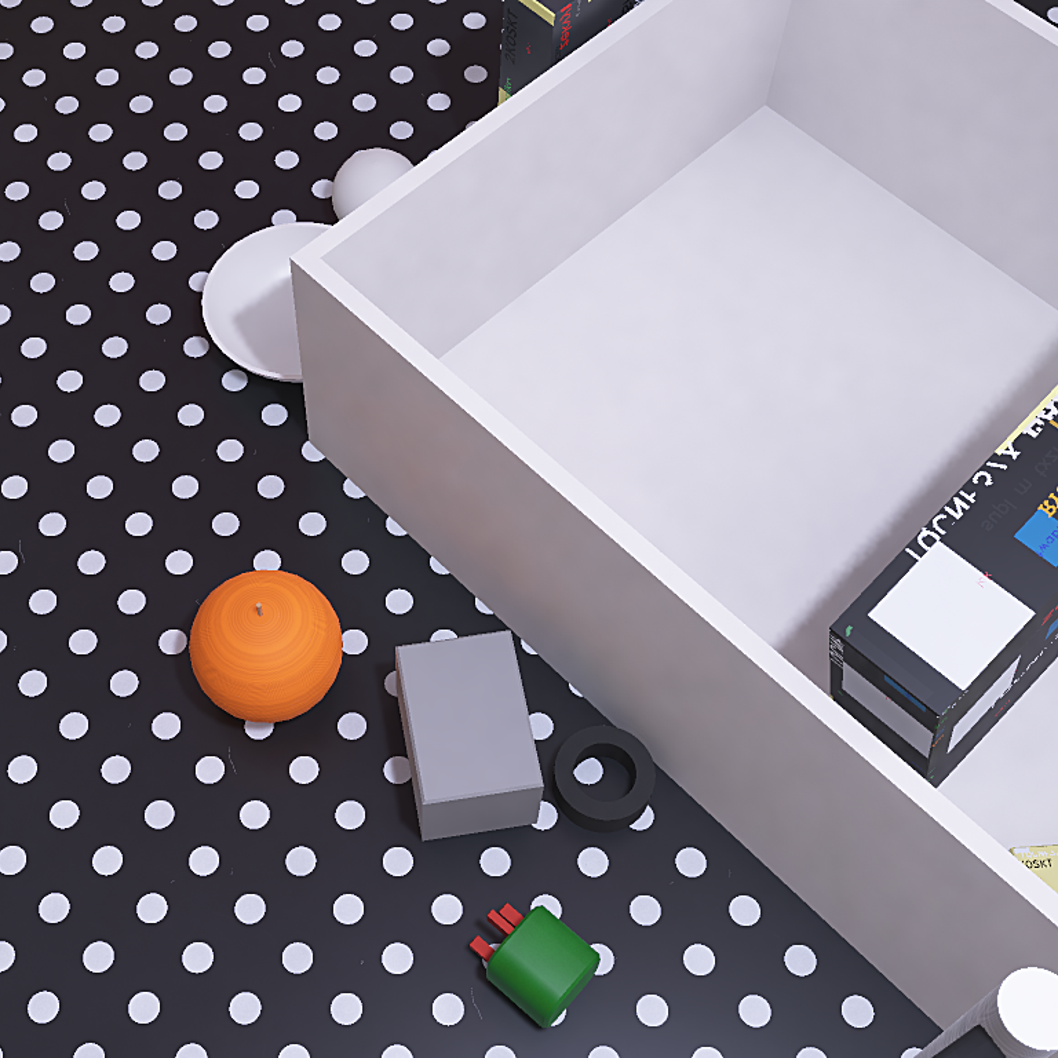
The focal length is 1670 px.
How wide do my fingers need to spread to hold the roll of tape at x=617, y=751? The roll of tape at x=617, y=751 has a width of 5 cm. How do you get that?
Real size = 5.0 cm (your figure)
There's nothing to calculate: the width is 5.0 cm.
